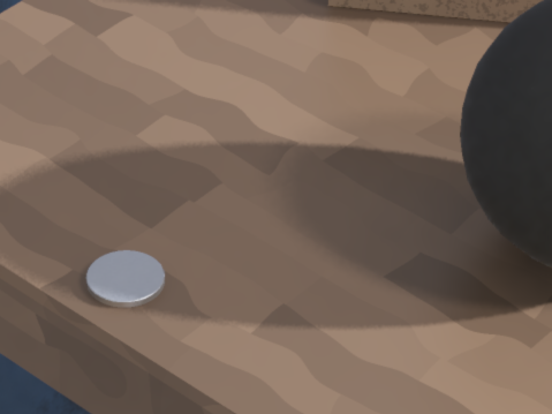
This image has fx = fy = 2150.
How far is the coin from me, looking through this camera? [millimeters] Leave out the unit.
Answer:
504
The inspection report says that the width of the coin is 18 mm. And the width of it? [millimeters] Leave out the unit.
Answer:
18
